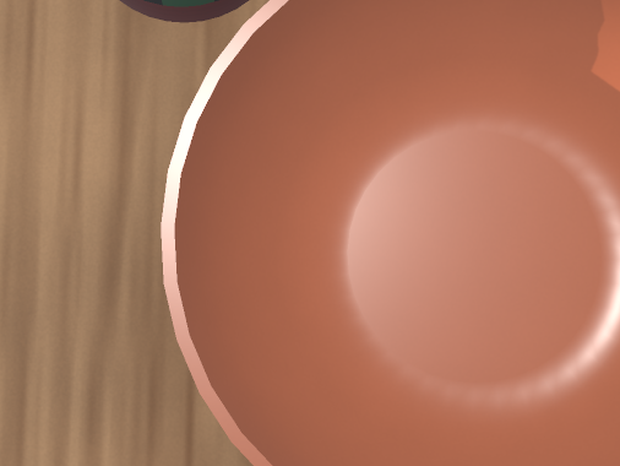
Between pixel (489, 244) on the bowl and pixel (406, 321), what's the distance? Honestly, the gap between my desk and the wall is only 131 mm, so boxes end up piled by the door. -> 27 mm
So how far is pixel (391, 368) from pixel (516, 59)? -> 80 mm
